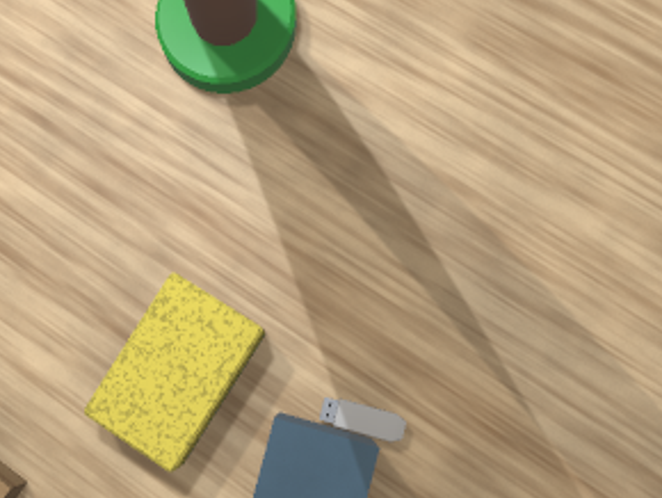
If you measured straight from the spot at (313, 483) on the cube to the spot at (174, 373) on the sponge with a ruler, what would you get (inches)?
4
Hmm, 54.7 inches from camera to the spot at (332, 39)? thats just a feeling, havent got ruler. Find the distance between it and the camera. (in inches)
19.7
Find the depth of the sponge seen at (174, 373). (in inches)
16.8
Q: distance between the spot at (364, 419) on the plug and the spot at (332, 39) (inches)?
9.5
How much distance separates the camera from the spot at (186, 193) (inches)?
18.9
